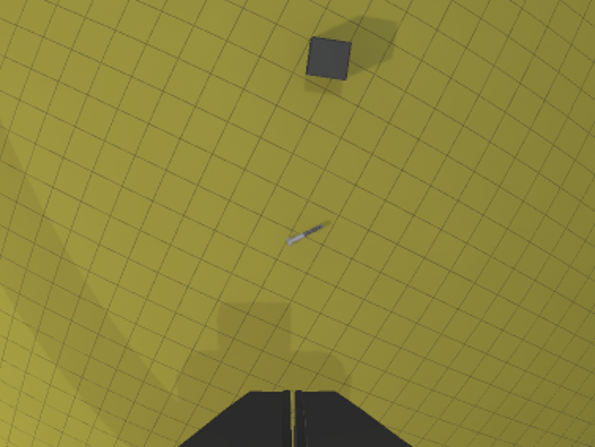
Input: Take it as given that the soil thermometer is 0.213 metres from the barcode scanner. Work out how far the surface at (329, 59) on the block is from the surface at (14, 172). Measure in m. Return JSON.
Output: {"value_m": 0.206}
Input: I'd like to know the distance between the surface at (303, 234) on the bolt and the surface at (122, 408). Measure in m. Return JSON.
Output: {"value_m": 0.188}
